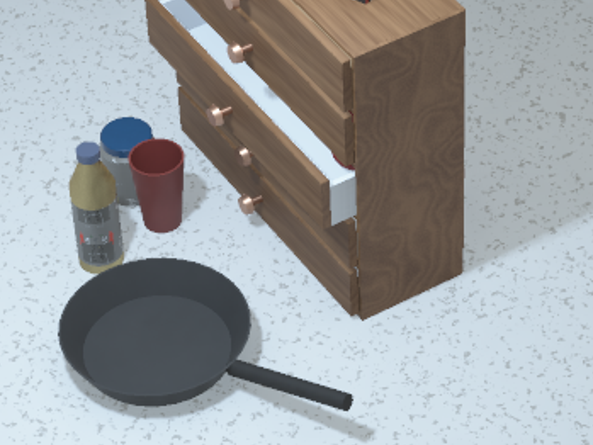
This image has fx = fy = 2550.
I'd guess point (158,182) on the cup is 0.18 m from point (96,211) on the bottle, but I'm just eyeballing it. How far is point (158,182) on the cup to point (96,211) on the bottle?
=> That's roughly 0.1 m.
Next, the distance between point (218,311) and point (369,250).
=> Looks like 0.22 m.
